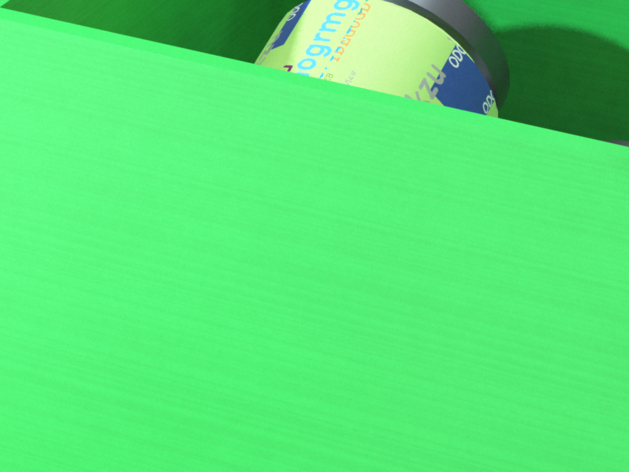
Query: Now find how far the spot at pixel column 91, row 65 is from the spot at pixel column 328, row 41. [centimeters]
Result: ~10.8 cm
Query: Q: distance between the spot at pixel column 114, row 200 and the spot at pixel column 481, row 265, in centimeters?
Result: It comes to 11.4 cm.
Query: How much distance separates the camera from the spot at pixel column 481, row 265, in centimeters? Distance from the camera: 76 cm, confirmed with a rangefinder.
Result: The depth is 76 cm.
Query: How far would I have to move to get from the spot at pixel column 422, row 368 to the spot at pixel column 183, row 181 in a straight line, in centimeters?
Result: It comes to 8.7 cm.
